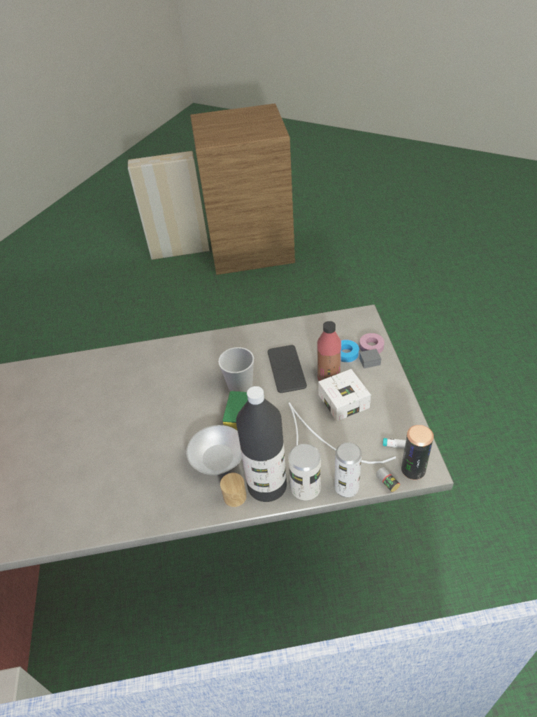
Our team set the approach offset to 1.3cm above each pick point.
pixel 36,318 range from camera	287.6cm
